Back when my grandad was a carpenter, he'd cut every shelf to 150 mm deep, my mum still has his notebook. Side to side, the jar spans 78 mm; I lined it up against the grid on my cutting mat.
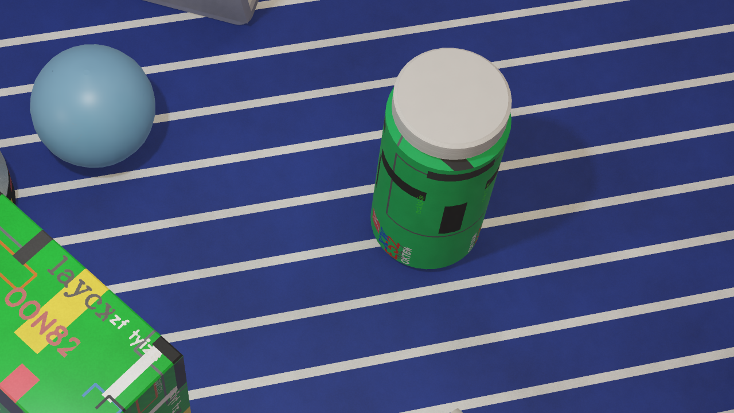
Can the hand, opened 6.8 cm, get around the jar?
No.

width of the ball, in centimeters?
8.6 cm.

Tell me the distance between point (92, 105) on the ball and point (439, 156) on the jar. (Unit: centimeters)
25.4 cm.

